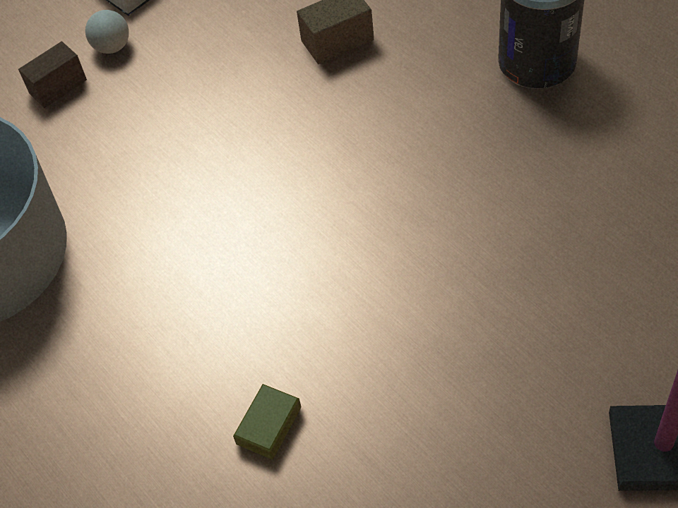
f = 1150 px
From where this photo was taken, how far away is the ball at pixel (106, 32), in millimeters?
1126 mm
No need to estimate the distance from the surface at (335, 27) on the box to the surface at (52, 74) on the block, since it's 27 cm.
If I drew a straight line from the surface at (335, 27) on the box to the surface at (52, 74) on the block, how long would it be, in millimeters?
270 mm
